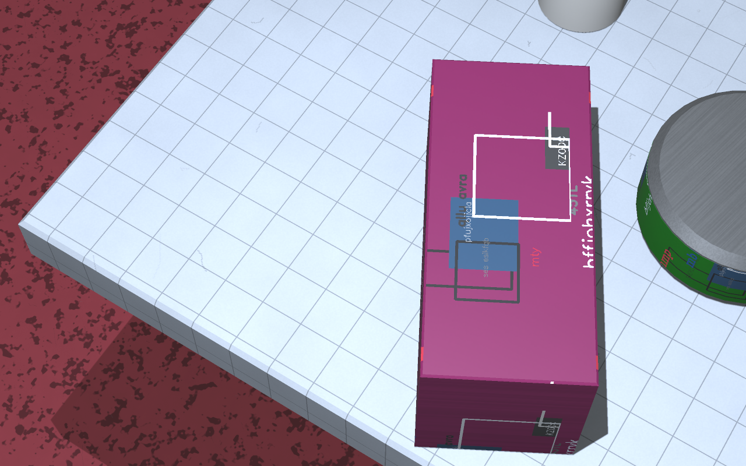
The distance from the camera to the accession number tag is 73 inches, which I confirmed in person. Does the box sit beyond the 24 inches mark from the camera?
No.
